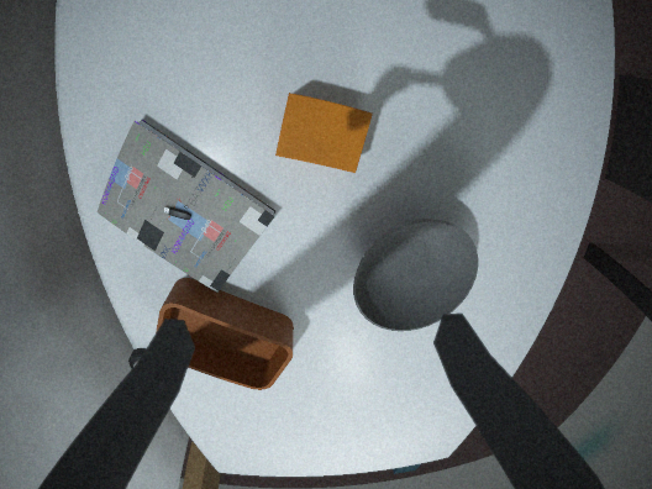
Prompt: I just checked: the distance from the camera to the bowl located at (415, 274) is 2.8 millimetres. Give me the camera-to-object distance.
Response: That 2.8 millimetres doesn't fit this picture. I'd estimate 412 millimetres.

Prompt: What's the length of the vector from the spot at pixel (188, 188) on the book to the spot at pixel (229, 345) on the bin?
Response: About 275 millimetres

